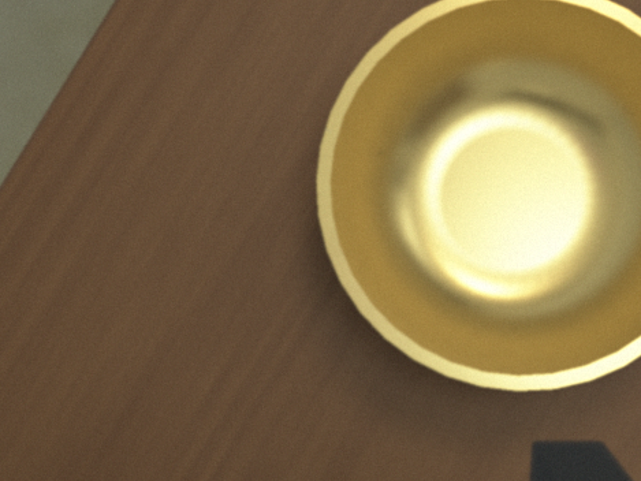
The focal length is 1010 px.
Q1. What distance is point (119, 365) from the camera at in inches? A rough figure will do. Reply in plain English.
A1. It's about 10 in away.

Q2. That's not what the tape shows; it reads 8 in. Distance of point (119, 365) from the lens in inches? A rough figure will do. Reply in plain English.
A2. You said it's 8 in.

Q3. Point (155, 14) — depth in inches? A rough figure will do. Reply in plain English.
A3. It's 8 in away.

